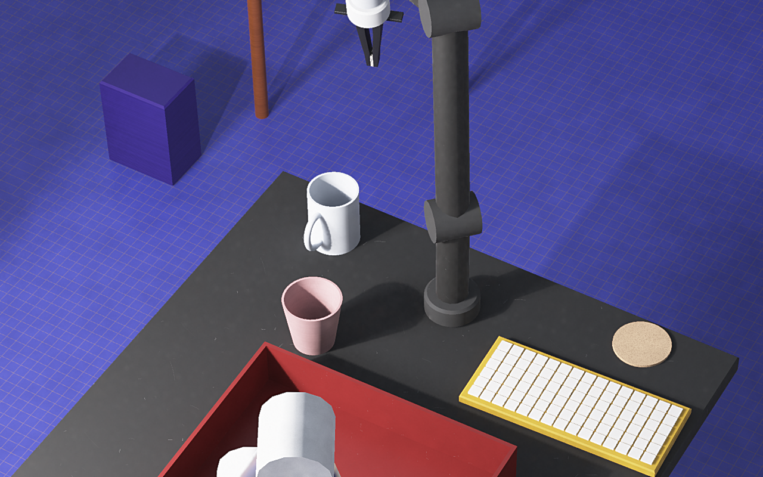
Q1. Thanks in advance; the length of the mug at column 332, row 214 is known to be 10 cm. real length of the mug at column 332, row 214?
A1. 10 cm

